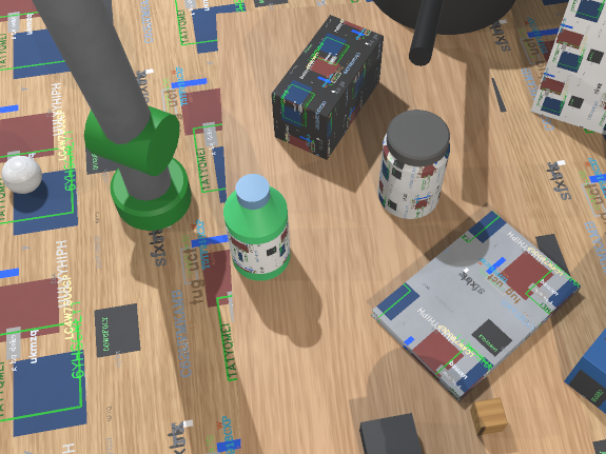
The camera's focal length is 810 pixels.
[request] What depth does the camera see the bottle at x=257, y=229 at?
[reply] 73.1 centimetres
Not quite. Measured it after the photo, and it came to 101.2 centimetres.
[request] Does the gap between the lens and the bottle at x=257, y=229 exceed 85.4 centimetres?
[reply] yes
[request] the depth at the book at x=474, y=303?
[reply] 107.5 centimetres
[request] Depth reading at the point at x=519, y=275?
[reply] 109.6 centimetres
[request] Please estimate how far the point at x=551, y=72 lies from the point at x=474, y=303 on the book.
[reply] 37.2 centimetres
